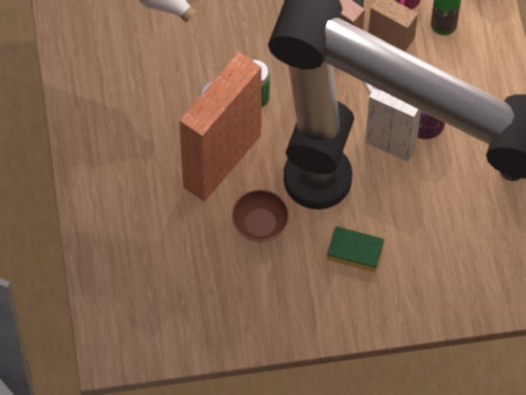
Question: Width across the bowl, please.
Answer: 0.11 m

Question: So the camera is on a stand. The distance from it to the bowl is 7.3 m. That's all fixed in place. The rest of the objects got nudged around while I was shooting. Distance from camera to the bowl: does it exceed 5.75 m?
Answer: Yes

